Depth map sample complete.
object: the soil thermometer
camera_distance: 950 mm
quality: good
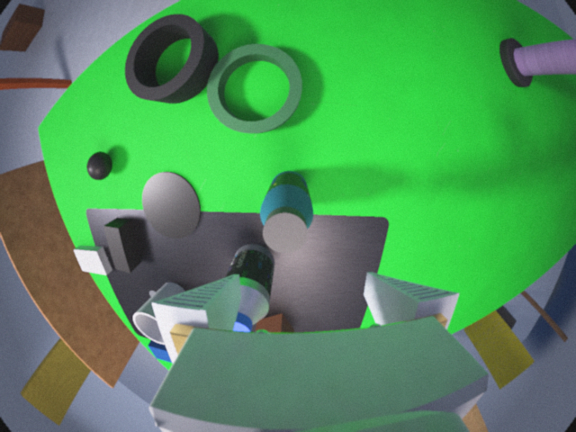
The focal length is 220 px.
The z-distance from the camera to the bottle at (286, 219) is 141 mm.
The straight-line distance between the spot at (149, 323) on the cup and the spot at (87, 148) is 305 mm.
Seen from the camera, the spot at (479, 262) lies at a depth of 296 mm.
